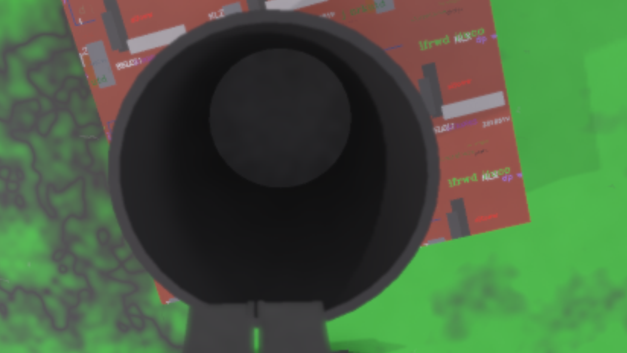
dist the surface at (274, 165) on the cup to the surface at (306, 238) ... 44mm.
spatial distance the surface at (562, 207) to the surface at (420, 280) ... 65mm.
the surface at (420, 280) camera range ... 283mm.
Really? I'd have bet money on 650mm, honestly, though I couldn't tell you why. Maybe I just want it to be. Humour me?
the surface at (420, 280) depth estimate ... 283mm.
